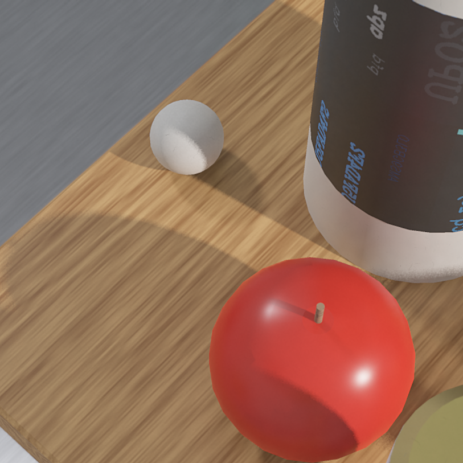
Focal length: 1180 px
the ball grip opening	2.9 centimeters.
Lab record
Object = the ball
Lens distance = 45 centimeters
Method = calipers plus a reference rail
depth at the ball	45 centimeters.
